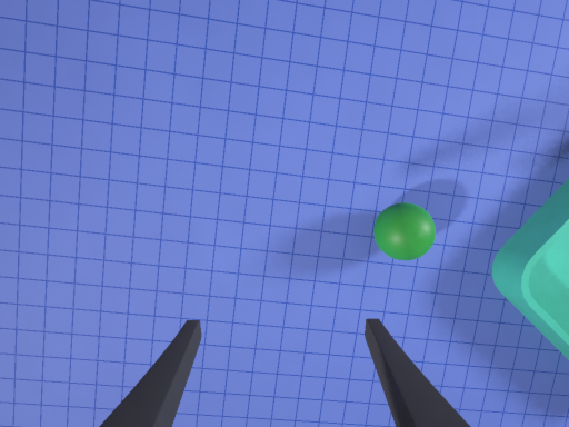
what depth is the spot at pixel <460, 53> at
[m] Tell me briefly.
Roughly 0.225 meters.
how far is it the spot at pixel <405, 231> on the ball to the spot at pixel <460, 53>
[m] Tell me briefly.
That's roughly 0.138 meters.
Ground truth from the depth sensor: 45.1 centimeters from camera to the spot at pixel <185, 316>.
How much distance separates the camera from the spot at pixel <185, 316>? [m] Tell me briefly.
That's 0.451 meters.
